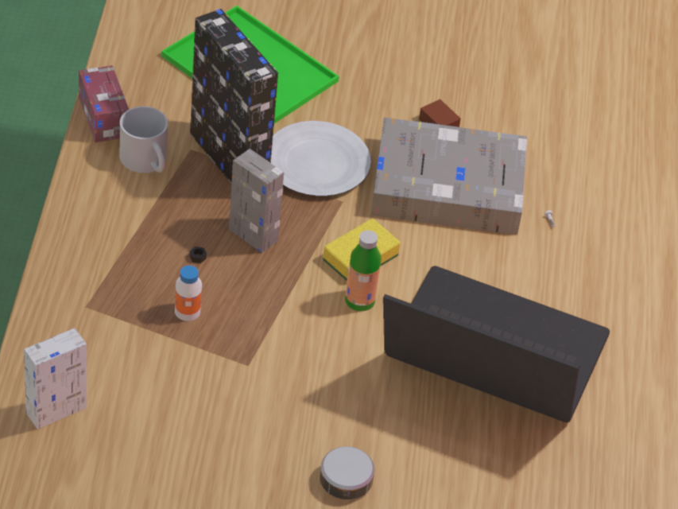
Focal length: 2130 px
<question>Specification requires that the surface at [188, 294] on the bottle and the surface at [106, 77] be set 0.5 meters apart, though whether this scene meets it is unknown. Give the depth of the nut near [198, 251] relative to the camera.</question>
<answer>about 3.67 meters</answer>
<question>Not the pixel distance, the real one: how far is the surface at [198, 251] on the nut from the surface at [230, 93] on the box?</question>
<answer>about 0.28 meters</answer>
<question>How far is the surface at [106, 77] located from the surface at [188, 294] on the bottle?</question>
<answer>about 0.54 meters</answer>
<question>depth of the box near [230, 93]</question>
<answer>about 3.66 meters</answer>
